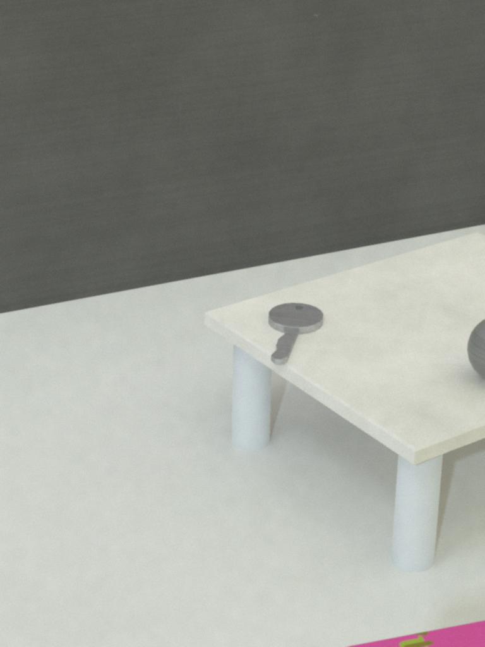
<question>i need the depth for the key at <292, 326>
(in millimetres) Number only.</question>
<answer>739</answer>
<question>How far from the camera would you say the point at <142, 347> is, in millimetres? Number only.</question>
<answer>873</answer>
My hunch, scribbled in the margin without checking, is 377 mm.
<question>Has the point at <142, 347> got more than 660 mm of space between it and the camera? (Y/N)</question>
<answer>Y</answer>
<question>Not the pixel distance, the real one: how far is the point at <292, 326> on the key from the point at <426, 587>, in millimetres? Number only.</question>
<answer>133</answer>
